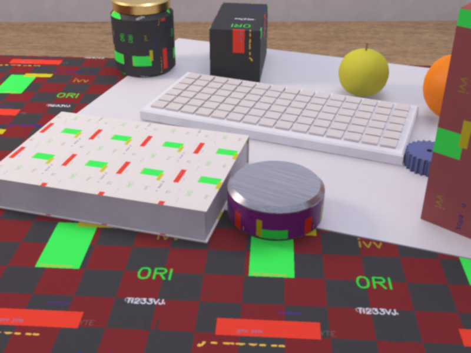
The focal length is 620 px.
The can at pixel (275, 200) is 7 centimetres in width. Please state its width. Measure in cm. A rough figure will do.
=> 7
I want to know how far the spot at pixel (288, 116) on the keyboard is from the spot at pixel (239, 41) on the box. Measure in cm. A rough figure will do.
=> 13
